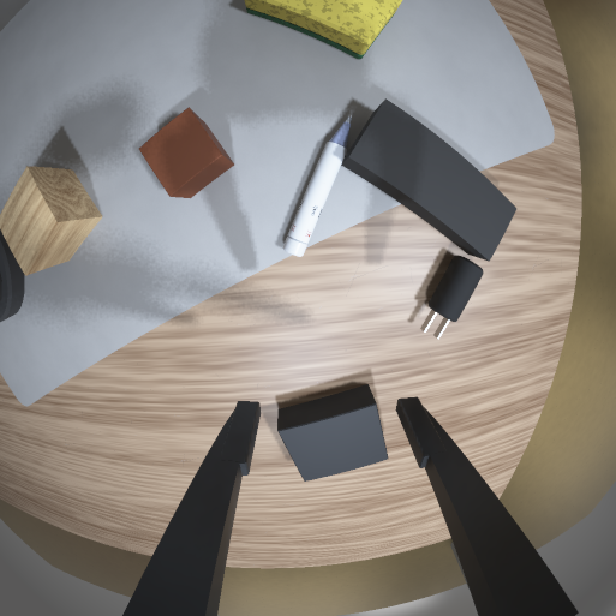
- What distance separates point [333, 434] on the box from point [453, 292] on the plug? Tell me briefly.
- About 0.128 metres apart.
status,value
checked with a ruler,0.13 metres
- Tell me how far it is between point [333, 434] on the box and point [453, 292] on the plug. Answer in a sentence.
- I get 0.13 metres.
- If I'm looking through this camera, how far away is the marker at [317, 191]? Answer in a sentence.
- It's 0.159 metres away.
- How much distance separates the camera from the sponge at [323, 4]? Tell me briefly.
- 0.108 metres from the camera.
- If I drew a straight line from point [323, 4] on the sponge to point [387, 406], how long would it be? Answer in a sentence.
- It comes to 0.295 metres.
